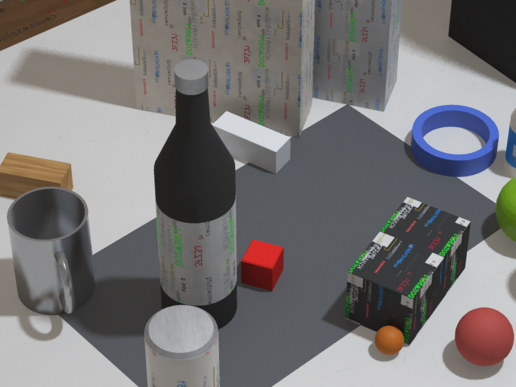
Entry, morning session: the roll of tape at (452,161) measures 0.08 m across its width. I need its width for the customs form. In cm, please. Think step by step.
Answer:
Physical size = 8.0 cm, as given
So the width is 8.0 cm.
